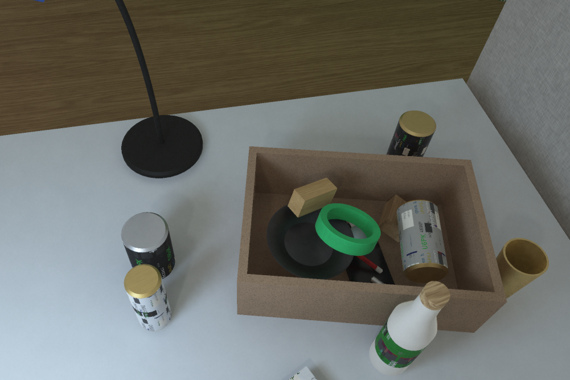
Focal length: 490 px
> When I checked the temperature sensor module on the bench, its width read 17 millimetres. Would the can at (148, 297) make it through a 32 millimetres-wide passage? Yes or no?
no
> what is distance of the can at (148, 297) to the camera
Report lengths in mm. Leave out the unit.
684
